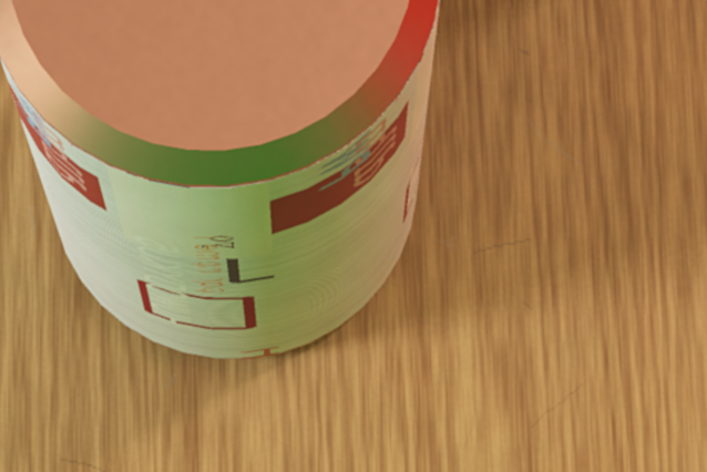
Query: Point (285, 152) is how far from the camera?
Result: 412 mm
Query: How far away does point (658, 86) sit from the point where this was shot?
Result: 541 mm
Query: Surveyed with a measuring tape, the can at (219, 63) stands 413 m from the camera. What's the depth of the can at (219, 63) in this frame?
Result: It looks closer to 413 mm, so I'd double-check that 413 m.
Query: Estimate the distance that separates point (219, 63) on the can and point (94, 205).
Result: 42 mm
